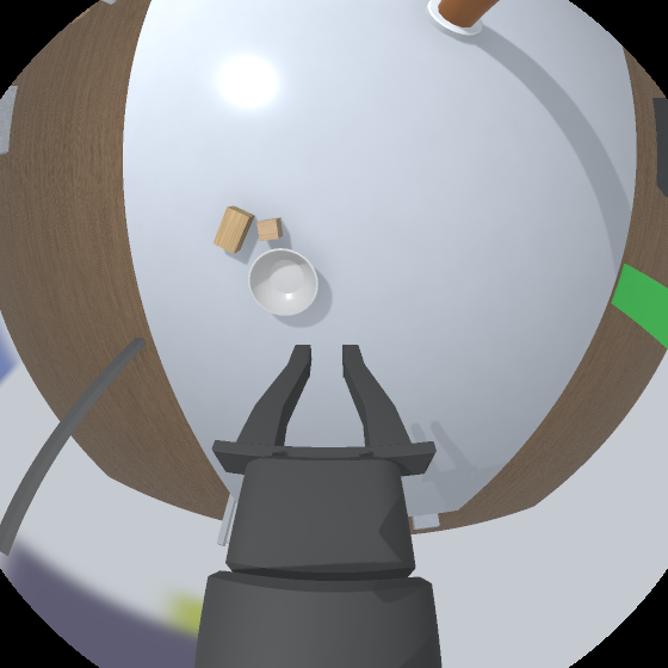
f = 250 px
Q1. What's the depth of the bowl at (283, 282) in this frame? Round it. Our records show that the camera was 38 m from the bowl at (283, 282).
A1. About 38 cm, going by the photo. Is 38 m a typo?

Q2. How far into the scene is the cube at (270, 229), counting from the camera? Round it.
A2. 32 cm

